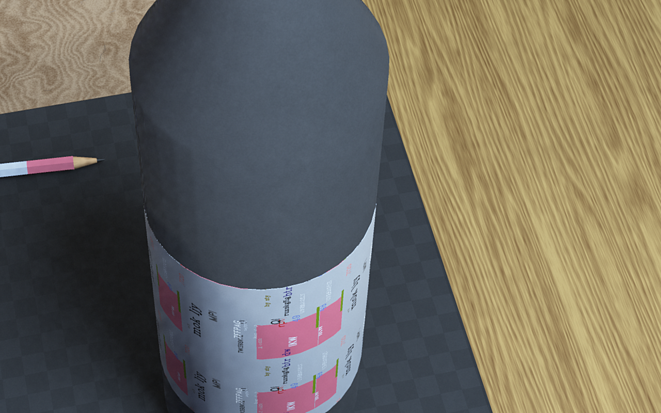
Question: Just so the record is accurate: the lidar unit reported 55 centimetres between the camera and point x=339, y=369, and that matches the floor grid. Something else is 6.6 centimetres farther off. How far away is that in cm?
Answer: 61.6 centimetres

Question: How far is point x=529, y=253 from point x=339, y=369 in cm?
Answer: 80.5 centimetres

